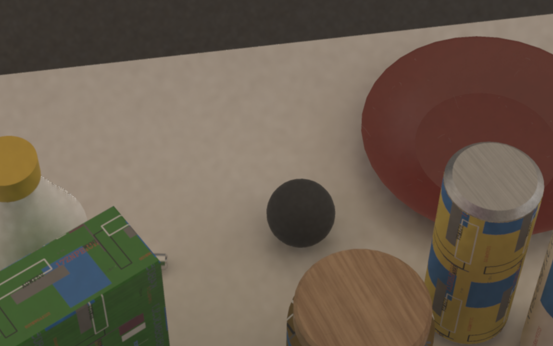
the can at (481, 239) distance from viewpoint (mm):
690
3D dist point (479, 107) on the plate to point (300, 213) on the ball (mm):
172
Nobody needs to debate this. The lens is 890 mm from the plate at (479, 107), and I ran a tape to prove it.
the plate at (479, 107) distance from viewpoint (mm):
890
